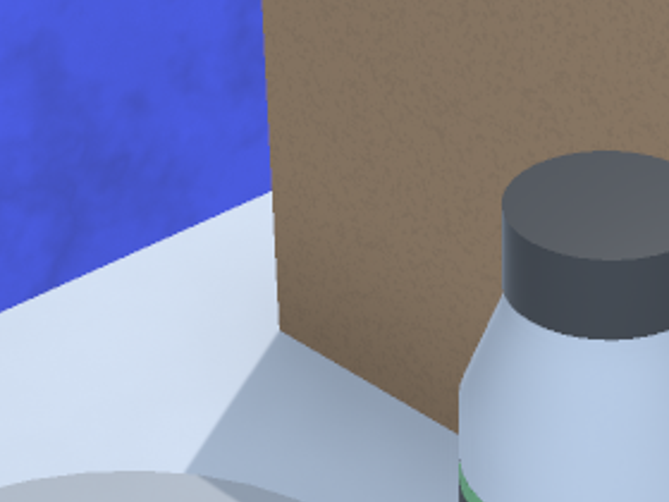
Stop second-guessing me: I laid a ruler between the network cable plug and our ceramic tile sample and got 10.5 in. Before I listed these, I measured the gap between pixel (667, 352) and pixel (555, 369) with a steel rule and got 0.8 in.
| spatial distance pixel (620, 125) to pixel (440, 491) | 4.5 in |
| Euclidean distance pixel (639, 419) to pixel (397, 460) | 6.9 in |
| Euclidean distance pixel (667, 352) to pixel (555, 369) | 0.8 in |
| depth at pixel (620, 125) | 23.2 in |
